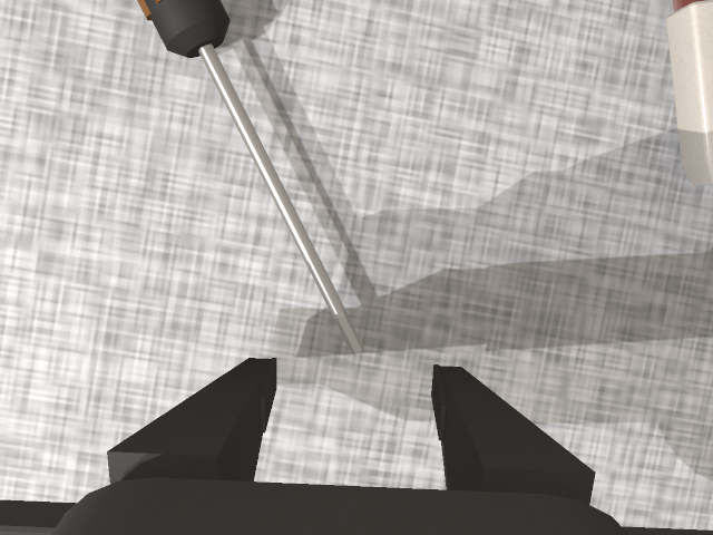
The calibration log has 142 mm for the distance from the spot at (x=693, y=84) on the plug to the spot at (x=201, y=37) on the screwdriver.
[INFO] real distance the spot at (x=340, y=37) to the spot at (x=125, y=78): 64 mm.
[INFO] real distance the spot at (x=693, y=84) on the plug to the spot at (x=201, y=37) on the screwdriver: 142 mm.
